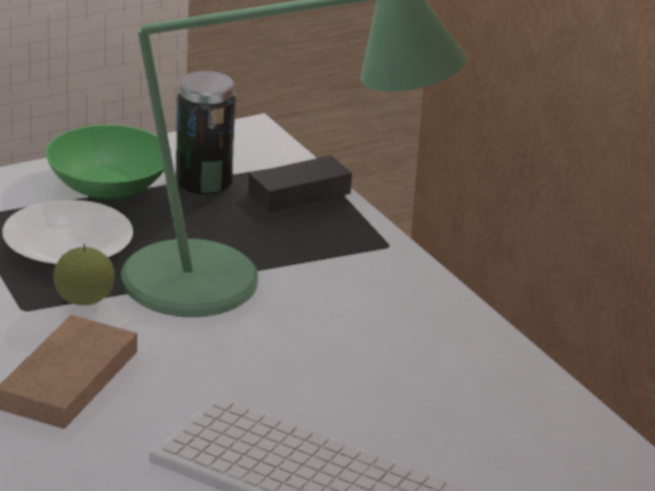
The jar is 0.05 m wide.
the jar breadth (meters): 0.05
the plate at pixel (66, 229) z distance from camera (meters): 1.91
